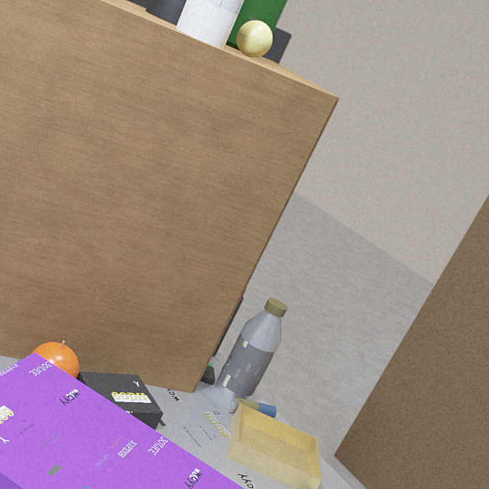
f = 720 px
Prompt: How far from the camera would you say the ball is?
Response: 85.9 centimetres

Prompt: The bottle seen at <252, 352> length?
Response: 16.1 centimetres

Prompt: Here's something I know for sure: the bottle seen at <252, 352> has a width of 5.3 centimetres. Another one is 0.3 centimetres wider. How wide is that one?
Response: 5.6 centimetres

